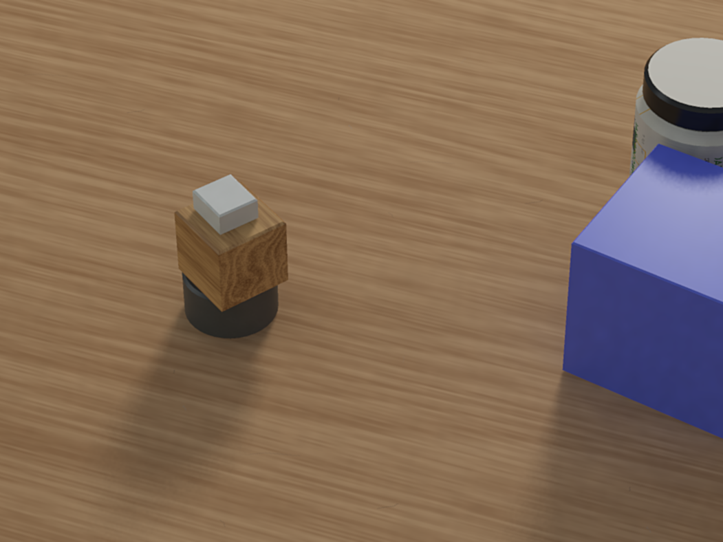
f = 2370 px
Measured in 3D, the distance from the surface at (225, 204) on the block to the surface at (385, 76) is 0.23 m.
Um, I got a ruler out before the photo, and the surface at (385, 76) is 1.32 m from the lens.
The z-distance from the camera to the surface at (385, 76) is 1.32 m.
